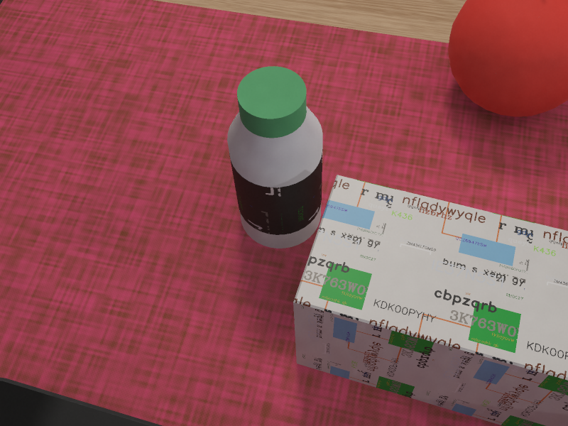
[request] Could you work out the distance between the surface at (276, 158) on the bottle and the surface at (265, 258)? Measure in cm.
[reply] 7.8 cm
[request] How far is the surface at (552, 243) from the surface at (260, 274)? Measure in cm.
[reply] 14.8 cm
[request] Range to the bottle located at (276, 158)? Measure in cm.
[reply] 29.8 cm
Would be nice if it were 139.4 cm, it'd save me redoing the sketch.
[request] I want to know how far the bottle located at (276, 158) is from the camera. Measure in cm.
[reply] 29.8 cm
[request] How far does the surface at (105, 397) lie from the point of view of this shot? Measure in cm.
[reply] 32.3 cm
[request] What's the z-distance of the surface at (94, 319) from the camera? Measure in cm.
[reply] 34.4 cm
